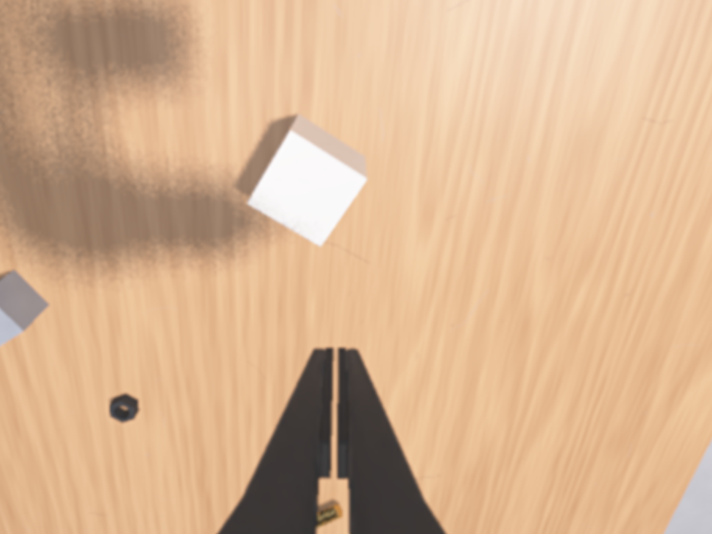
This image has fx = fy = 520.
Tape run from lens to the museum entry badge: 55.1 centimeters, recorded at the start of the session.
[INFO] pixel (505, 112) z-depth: 26.1 centimeters
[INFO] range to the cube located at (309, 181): 23.5 centimeters
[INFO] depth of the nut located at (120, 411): 34.2 centimeters
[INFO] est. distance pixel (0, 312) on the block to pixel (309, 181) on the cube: 18.7 centimeters
